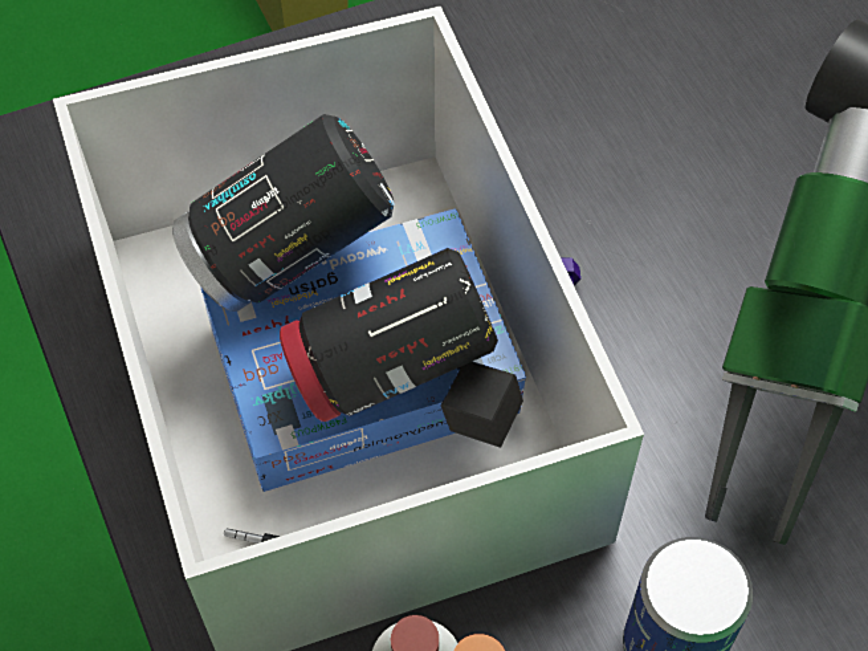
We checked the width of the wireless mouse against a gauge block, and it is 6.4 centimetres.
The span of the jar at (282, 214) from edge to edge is 8.4 centimetres.
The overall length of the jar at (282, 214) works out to 15.4 centimetres.
